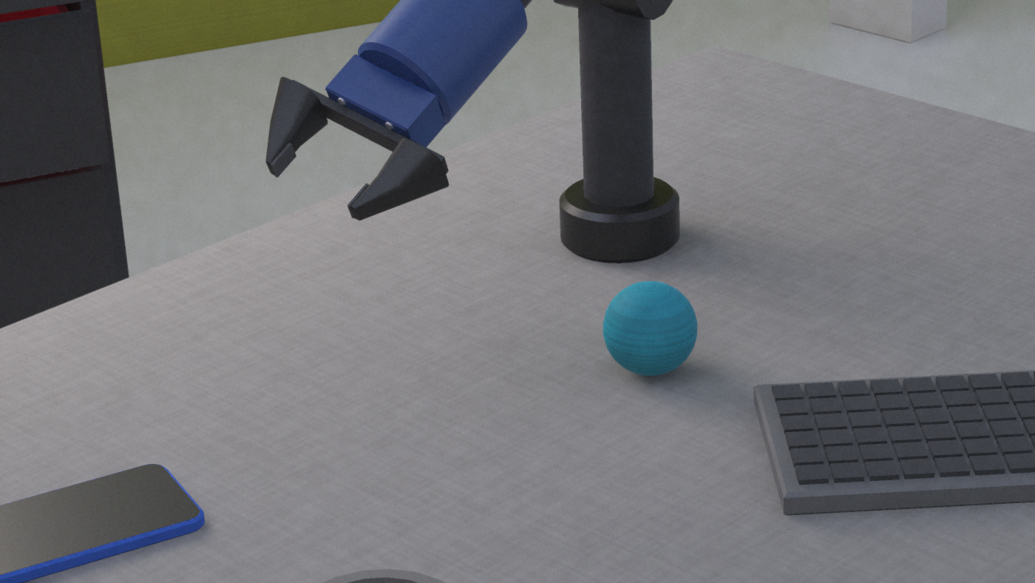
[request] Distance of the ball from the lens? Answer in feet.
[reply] 4.6 feet
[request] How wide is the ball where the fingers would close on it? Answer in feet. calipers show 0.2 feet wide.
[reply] 0.2 feet
